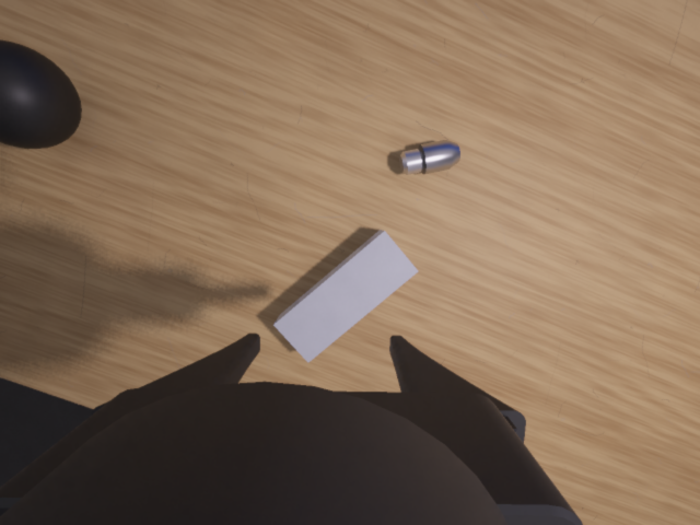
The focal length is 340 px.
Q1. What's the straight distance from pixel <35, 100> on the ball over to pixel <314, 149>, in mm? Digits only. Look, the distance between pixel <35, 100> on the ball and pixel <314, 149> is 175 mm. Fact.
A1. 175

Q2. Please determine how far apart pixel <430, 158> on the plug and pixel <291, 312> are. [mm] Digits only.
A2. 153

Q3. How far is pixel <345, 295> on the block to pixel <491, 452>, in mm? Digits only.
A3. 189

